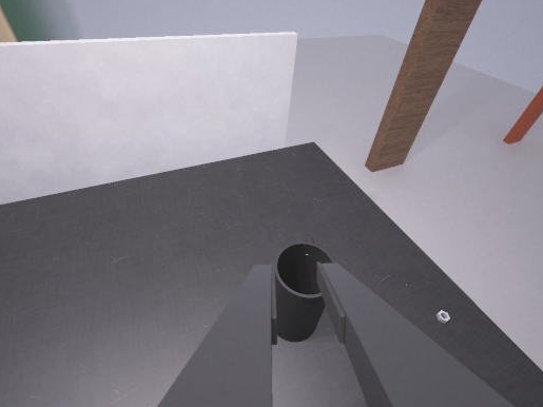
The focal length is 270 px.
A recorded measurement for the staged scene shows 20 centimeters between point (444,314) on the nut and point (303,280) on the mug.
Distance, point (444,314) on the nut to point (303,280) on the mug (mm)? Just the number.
200
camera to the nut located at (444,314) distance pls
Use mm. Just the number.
379
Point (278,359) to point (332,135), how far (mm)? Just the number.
2234
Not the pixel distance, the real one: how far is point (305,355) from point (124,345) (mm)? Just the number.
213
